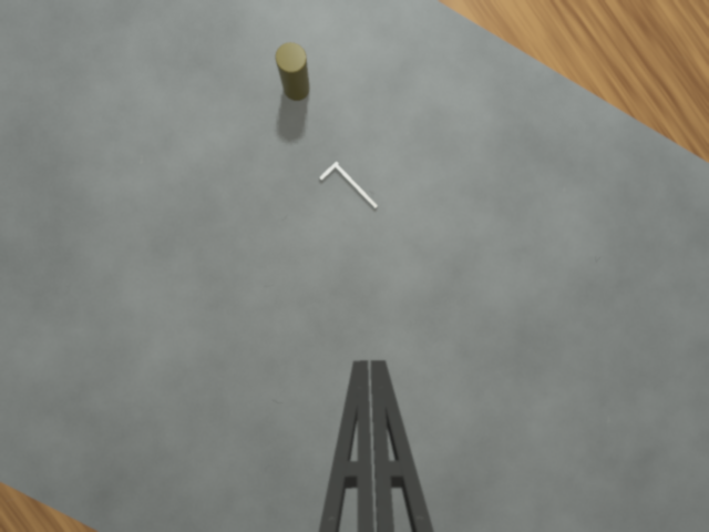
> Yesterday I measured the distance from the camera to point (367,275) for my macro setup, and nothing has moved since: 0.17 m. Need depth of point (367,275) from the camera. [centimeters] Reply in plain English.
The depth is 17 centimetres.
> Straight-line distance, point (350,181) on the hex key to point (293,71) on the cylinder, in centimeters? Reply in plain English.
5 centimetres
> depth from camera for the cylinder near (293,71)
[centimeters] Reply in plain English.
The depth is 14.6 centimetres.
